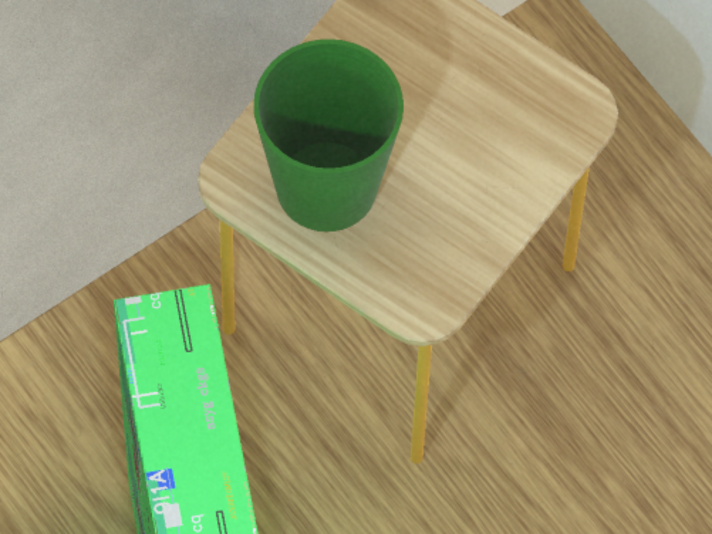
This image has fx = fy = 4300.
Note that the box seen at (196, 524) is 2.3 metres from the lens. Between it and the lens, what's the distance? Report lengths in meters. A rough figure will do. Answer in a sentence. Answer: The box seen at (196, 524) is at a depth of 2.3 metres.
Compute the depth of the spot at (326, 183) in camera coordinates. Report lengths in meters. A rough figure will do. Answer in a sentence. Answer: The range from the camera to the spot at (326, 183) is 2.4 metres.
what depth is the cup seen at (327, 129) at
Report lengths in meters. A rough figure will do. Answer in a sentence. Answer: The range from the camera to the cup seen at (327, 129) is 2.5 metres.
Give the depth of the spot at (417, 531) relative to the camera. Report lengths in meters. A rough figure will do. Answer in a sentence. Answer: The camera is separated from the spot at (417, 531) by 2.6 metres.
